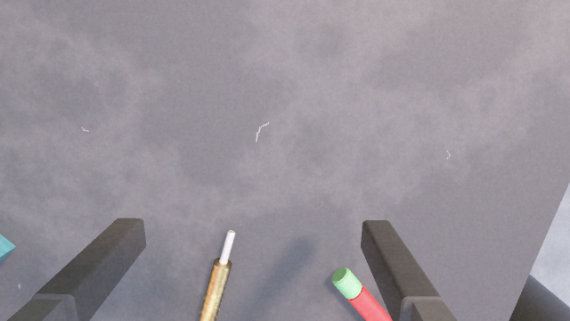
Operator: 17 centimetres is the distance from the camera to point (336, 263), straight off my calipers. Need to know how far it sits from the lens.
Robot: The distance between the lens and point (336, 263) is 17 centimetres.
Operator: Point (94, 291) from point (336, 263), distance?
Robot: The vector from point (94, 291) to point (336, 263) has a length of 11.4 centimetres.
